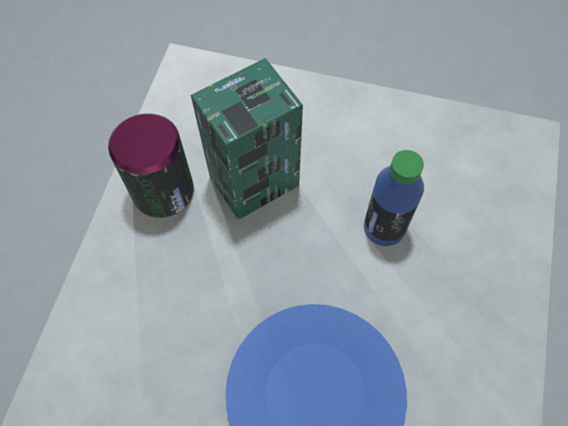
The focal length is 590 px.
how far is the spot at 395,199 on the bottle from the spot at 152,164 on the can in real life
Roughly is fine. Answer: 24 cm
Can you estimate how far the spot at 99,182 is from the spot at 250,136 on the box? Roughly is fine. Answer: 102 cm
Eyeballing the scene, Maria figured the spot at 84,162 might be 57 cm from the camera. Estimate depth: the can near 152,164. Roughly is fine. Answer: 59 cm
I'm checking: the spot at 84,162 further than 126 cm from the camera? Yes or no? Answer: Yes
